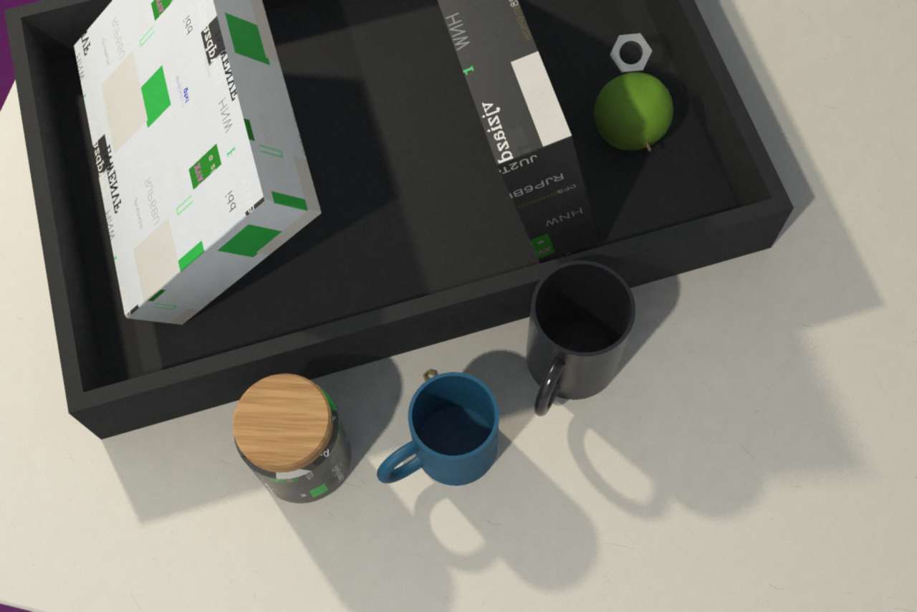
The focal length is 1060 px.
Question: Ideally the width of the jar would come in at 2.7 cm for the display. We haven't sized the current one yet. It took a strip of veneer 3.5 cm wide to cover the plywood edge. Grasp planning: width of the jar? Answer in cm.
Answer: about 7.7 cm

